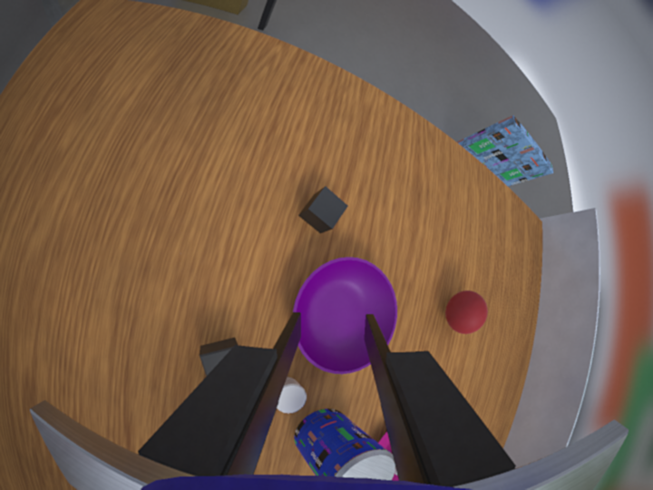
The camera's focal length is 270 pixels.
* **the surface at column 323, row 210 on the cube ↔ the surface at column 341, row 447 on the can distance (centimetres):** 24
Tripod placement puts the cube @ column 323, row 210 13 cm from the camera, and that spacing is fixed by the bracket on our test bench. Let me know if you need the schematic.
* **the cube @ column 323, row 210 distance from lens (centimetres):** 13
